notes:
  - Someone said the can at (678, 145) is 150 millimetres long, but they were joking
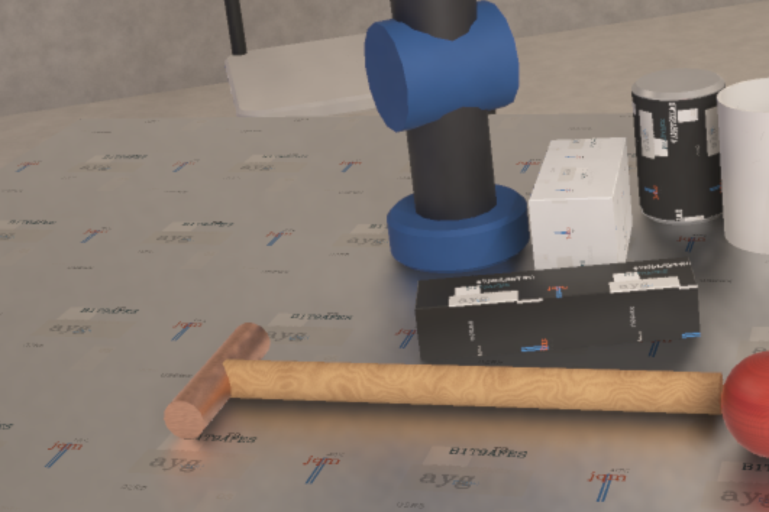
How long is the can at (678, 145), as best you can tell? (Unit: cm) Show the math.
Distance ≈ 119.9 cm
Endpoints: (678, 68), (678, 224)
Span in pixels = 224 - 68 = 156 px
Focal length ≈ 1510 px
True span = distance × span in pixels / focal length = 119.9 × 156 / 1510 = 12.4 cm
